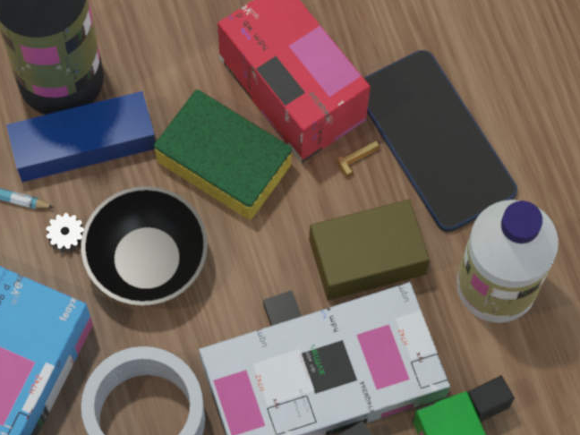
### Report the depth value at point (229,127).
1.43 m

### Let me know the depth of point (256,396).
1.34 m

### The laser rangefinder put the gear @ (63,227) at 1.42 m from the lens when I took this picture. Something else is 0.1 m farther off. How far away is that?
1.52 m

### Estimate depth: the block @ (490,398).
1.35 m

